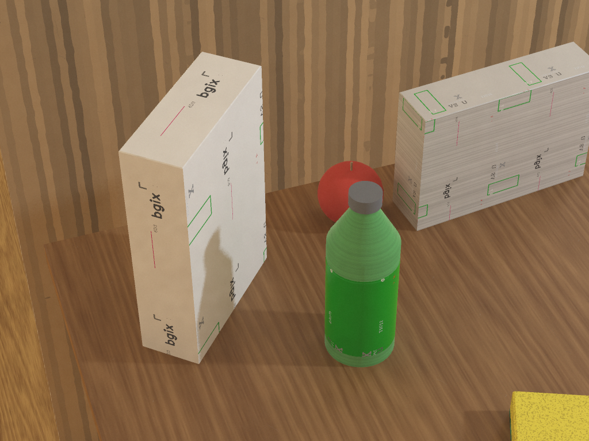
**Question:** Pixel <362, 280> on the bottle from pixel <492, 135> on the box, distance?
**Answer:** 268 mm.

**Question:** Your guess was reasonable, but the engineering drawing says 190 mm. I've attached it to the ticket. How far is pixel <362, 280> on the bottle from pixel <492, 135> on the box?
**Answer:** 190 mm.

